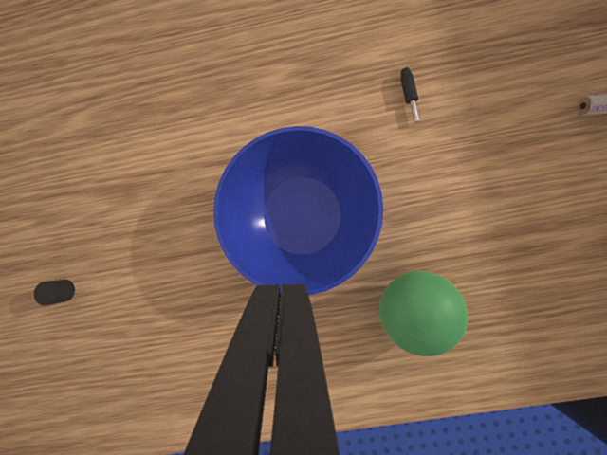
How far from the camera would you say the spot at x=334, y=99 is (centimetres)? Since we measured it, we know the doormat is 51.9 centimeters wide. 26.6 cm
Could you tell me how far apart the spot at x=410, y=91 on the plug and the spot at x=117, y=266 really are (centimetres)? 28.2 cm
